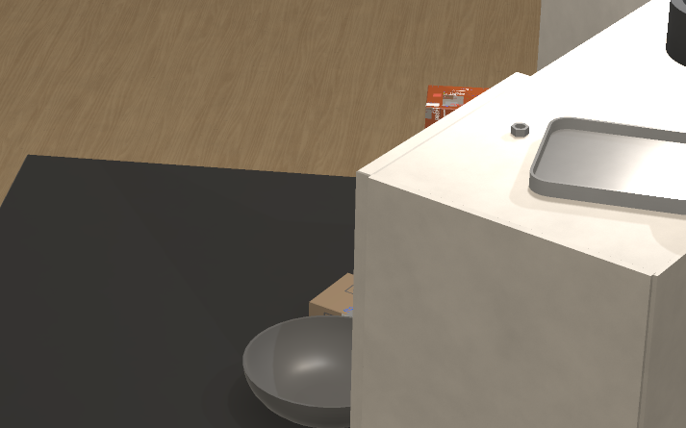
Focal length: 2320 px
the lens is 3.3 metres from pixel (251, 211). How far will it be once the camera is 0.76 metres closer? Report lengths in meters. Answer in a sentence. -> That would be 2.54 metres.
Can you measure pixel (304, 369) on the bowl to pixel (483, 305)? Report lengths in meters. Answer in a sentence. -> It comes to 0.85 metres.
